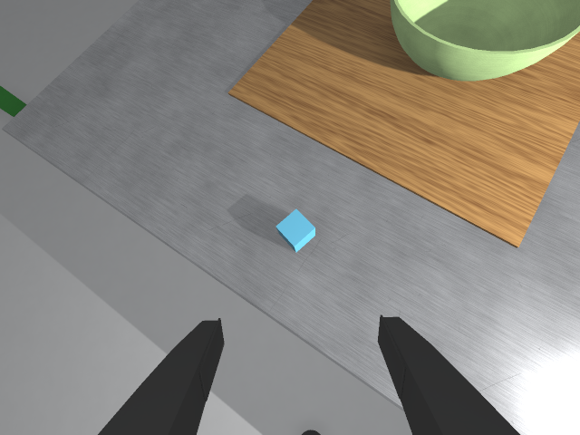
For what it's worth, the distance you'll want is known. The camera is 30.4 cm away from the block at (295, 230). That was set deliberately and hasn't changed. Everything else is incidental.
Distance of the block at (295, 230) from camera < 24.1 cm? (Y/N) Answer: N
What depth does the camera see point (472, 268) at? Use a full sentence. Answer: The range from the camera to point (472, 268) is 30.3 cm.
